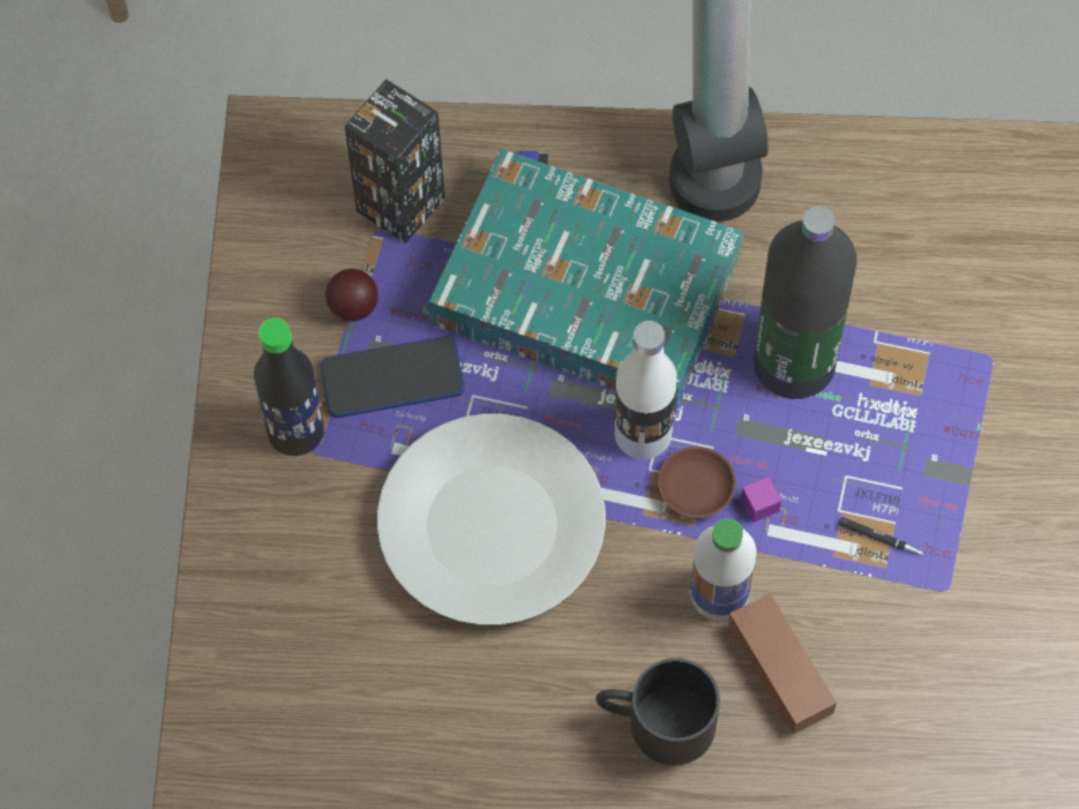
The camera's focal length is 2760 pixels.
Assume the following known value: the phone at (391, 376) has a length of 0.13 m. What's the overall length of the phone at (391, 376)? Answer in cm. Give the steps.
True size = 13.0 cm (from the question)
So the length is 13.0 cm.
